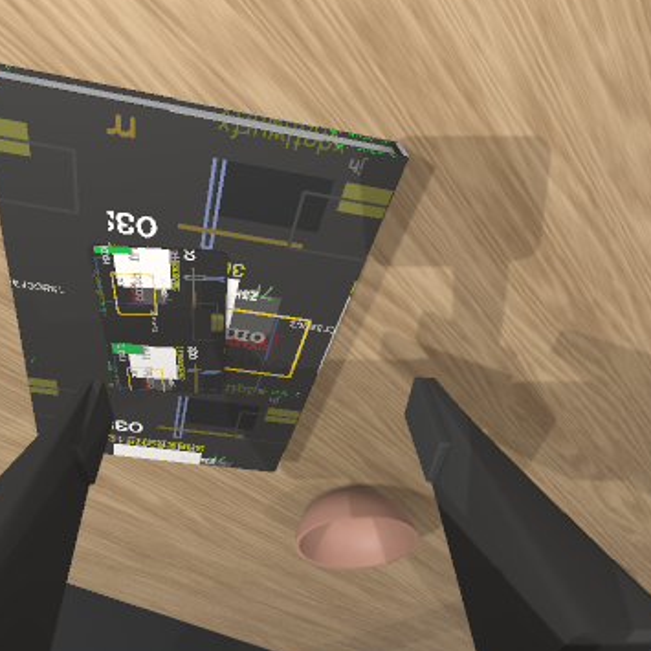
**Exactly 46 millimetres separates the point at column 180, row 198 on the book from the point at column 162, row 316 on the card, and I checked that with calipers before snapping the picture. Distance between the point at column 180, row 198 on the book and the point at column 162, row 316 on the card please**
46 millimetres.

